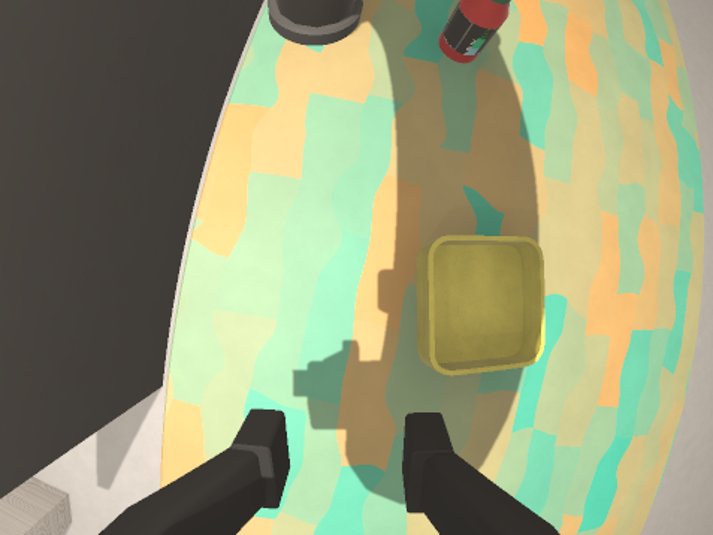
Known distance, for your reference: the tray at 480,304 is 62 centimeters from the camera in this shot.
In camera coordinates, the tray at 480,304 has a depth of 62 centimeters.
